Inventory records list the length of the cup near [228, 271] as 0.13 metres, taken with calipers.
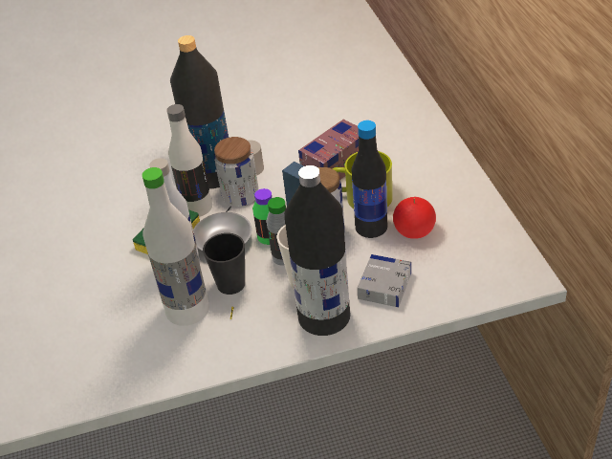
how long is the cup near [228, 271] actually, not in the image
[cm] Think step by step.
Real span ≈ 13.0 cm (given)
Answer: 13.0 cm
